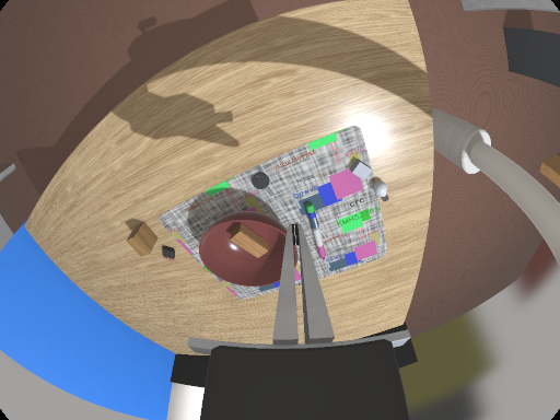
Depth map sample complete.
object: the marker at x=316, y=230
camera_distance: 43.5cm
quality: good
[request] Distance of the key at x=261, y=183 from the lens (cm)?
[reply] Depth: 38.1cm.
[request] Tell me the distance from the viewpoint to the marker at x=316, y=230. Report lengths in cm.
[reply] No need to estimate: it's 43.5cm.
